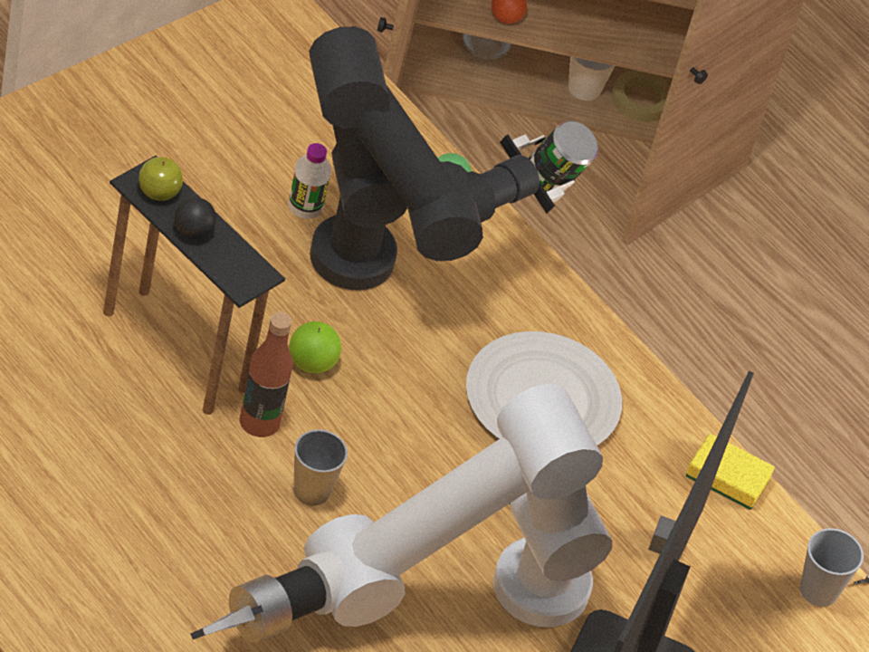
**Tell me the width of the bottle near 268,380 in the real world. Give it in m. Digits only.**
0.06

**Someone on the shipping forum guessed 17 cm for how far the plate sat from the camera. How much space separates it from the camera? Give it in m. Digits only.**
5.43

